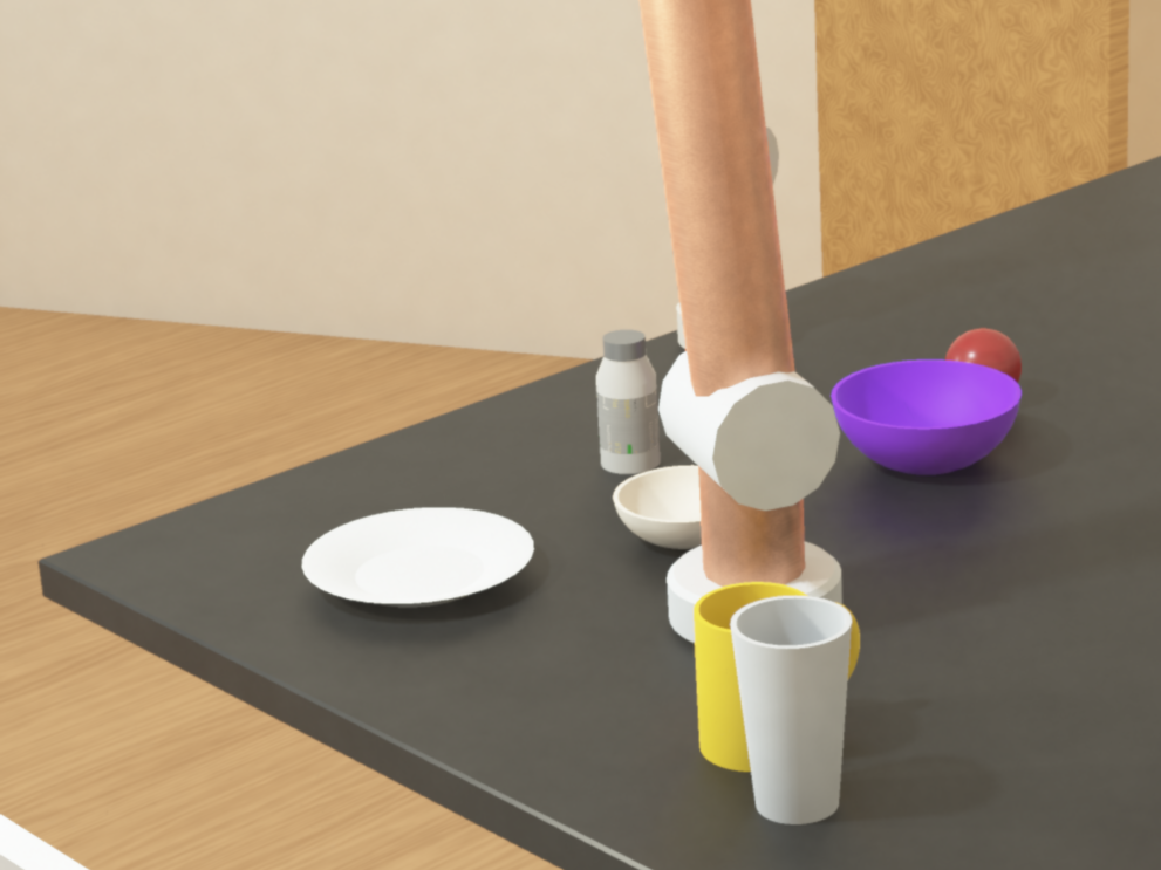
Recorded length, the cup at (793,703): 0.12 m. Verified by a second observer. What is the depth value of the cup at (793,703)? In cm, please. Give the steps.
Actual size = 12.0 cm (your figure)
Edge pixels: (791, 596), (791, 823)
Size in the image = 823 - 596 = 227 px
Focal length ≈ 2980 px
Distance from the camera = focal length * actual size / size in the image = 2980 * 12.0 / 227 = 157.5 cm
